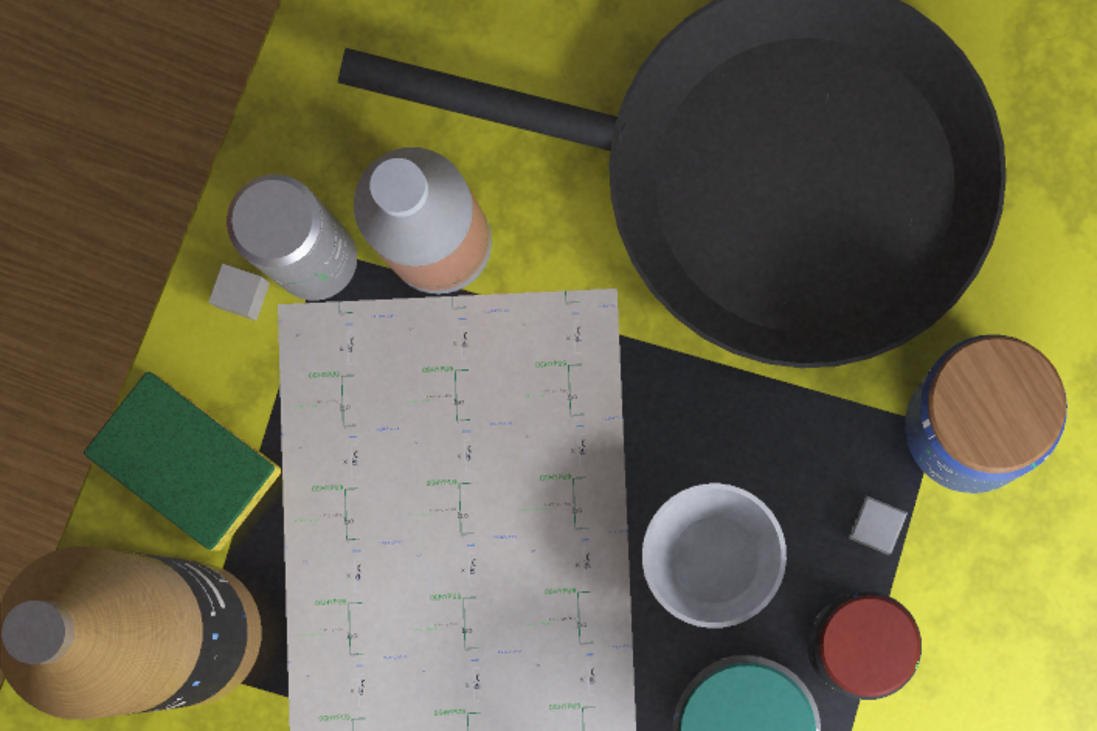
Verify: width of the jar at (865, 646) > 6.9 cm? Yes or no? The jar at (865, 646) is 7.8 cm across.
Yes.
